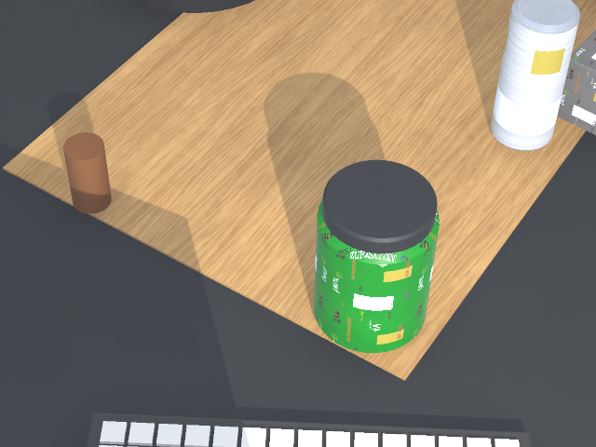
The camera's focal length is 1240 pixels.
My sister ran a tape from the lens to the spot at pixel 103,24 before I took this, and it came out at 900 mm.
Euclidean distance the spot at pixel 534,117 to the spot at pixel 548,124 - 16 mm
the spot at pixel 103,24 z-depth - 900 mm
